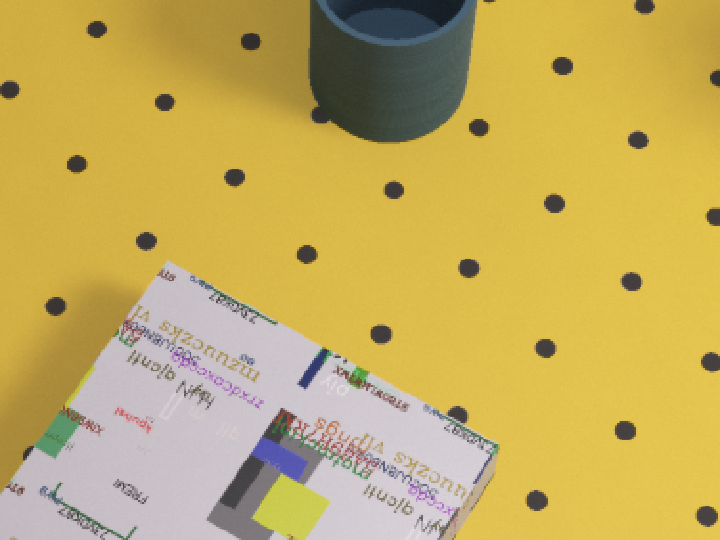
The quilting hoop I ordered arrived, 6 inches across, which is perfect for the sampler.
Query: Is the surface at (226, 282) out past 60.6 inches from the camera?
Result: No
